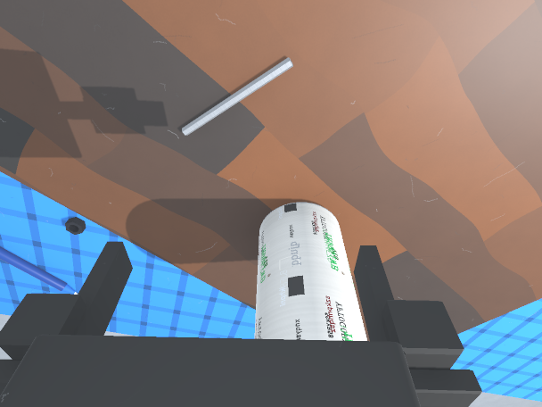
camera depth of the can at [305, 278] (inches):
7.7
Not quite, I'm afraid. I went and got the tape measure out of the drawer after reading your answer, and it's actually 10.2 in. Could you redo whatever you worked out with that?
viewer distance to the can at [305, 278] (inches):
10.2
